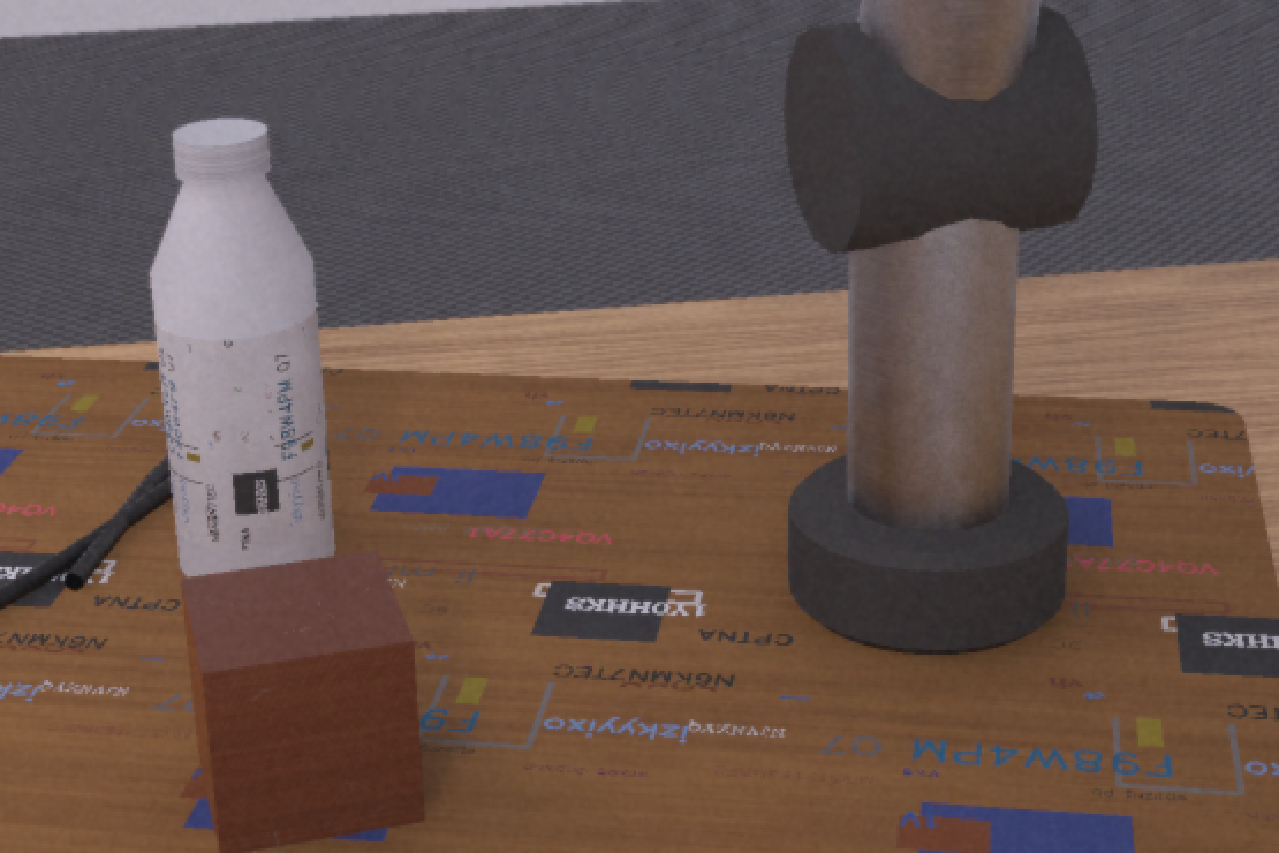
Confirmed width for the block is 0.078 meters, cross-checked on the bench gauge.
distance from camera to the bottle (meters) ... 0.989
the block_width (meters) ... 0.078
